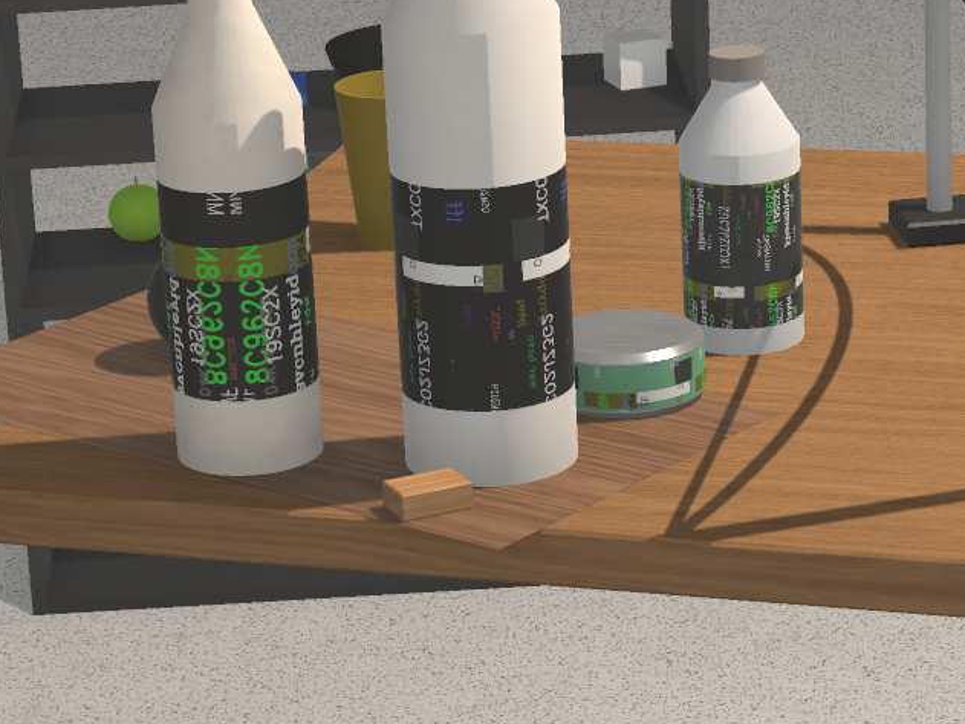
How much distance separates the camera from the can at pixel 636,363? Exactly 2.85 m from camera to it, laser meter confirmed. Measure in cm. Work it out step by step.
Depth = 285.0 cm (as stated)
So the depth is 285.0 cm.
